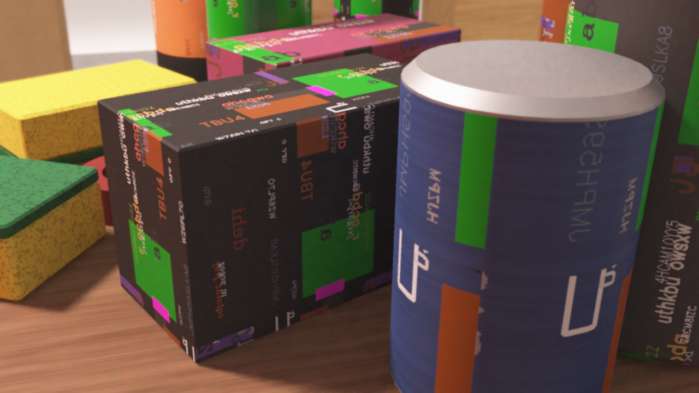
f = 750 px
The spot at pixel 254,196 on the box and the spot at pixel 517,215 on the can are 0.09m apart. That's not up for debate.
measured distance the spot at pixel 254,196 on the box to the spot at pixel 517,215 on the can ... 0.09m
